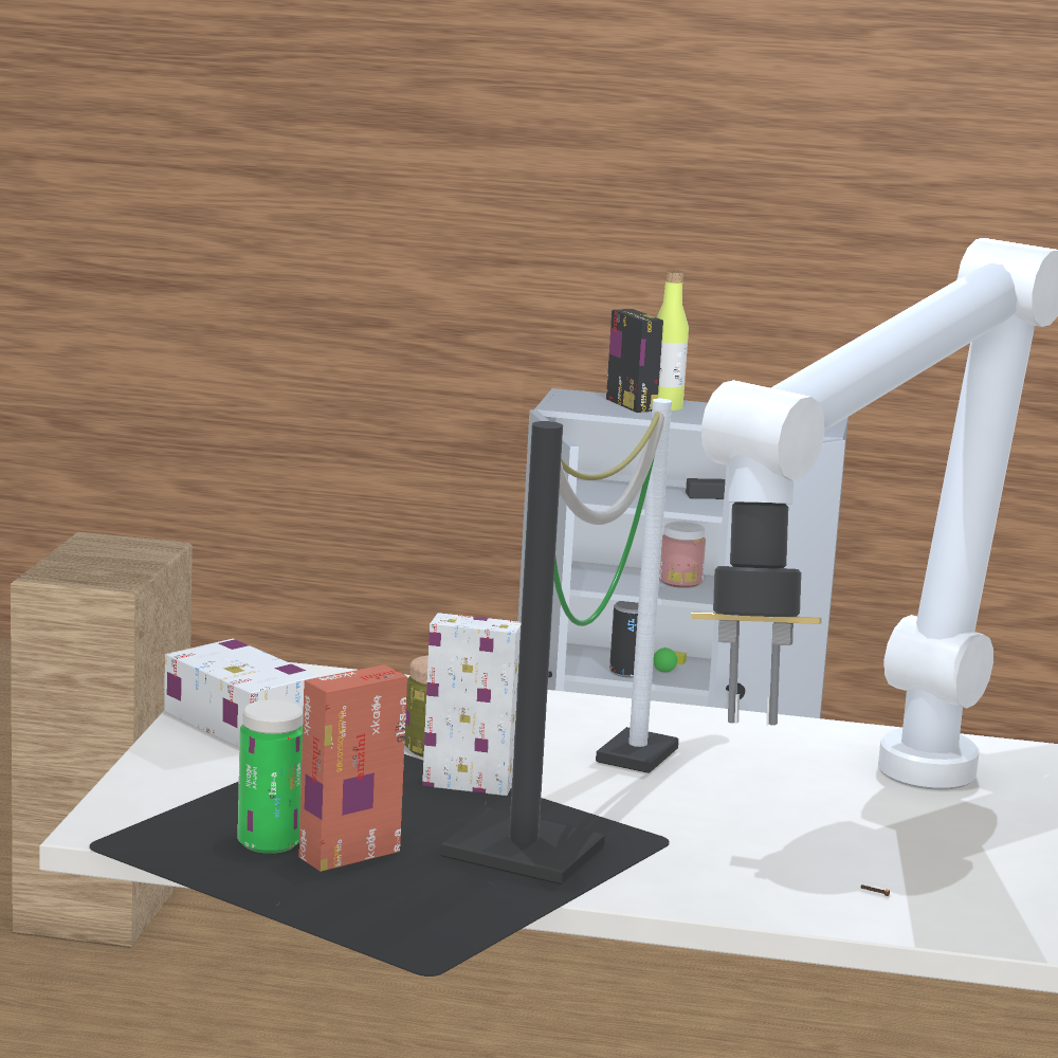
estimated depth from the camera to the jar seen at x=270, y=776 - 2.28 metres
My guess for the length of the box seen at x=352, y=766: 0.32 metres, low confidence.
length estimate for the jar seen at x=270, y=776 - 0.15 metres
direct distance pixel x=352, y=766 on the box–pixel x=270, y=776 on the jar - 0.08 metres
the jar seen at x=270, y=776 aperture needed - 0.06 metres
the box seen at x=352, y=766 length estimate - 0.19 metres
